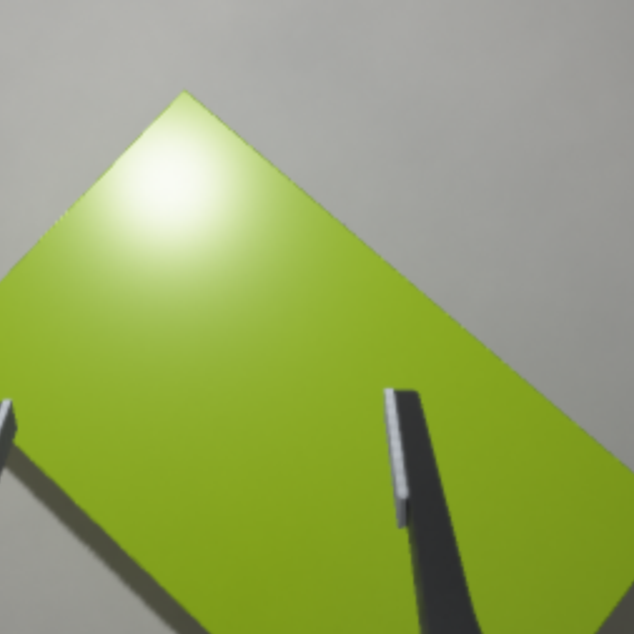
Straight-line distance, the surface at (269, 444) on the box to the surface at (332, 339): 1.7 in.
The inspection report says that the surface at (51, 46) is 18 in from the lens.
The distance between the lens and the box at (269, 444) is 14.7 in.
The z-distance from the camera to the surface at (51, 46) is 18 in.
